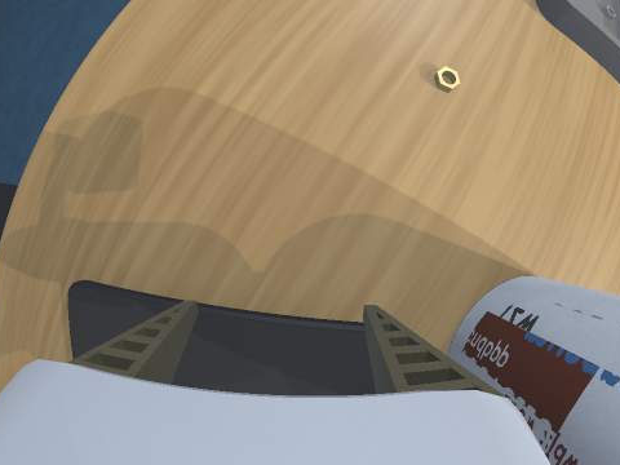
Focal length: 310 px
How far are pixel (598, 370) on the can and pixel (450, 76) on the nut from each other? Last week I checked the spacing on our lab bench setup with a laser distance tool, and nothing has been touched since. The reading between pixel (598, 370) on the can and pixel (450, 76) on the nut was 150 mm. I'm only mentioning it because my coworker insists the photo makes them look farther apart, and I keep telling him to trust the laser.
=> 150 mm.
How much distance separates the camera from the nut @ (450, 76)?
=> 142 mm.
